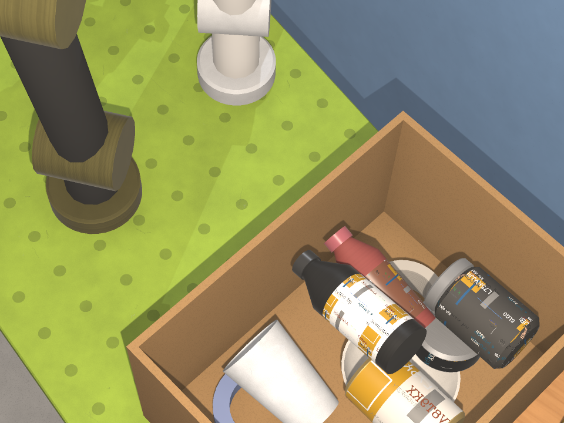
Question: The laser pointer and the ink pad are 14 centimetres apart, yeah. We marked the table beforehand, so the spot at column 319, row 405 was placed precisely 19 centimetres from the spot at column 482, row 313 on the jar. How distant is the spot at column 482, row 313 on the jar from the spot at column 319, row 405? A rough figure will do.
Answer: According to the information above, 19 centimetres.

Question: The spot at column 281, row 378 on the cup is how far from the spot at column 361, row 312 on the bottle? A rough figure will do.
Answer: It comes to 13 centimetres.

